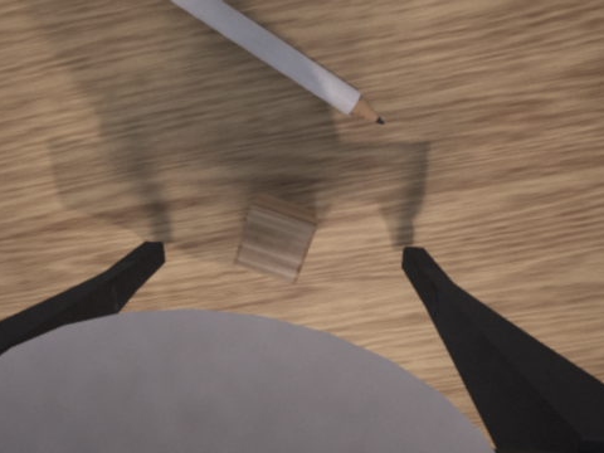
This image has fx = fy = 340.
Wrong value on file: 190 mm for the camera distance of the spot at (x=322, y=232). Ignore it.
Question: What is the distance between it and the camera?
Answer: 143 mm.

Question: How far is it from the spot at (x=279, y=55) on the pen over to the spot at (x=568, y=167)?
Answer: 117 mm.

